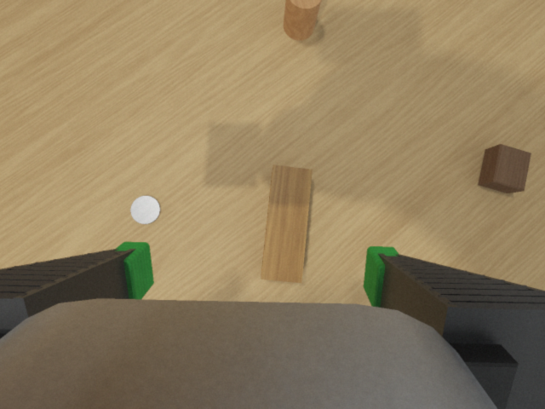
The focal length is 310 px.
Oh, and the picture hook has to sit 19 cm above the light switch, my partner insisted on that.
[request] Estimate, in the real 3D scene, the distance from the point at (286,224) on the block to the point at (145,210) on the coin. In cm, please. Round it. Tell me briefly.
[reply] Roughly 12 cm in a straight line.
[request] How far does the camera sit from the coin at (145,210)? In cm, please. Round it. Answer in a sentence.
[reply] The camera is 25 cm from the coin at (145,210).
